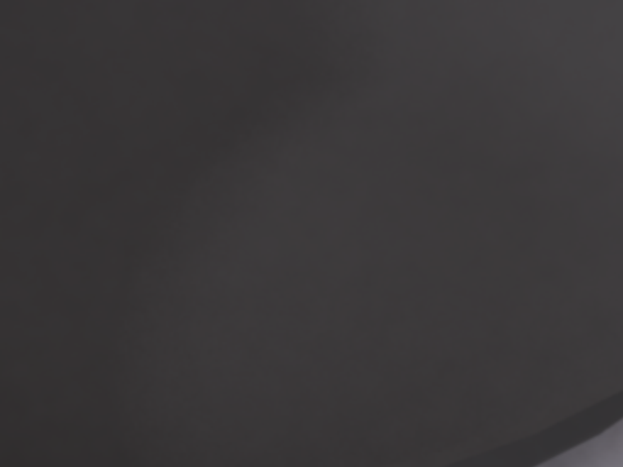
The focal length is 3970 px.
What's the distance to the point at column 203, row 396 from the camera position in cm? 54.7
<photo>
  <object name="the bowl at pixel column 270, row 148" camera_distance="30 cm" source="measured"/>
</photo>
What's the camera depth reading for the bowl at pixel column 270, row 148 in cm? 30
